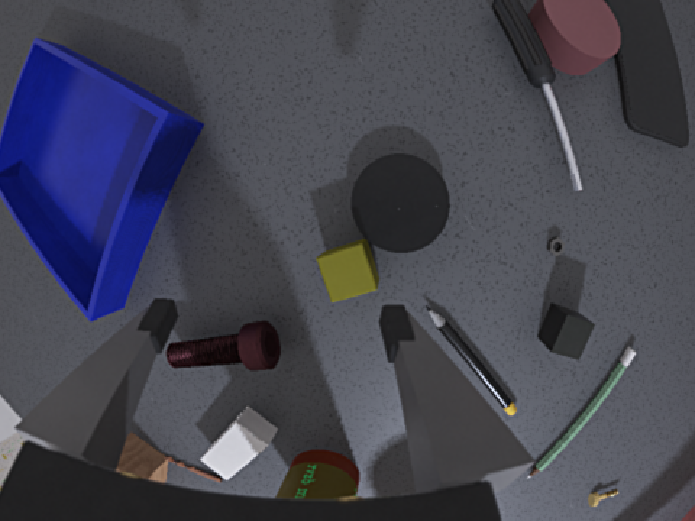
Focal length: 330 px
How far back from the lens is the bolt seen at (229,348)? roughly 18.8 cm
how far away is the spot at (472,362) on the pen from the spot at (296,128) roughly 17.5 cm
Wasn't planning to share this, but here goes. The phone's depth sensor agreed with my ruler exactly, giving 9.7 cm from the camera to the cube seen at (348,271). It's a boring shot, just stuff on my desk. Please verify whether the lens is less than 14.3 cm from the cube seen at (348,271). yes
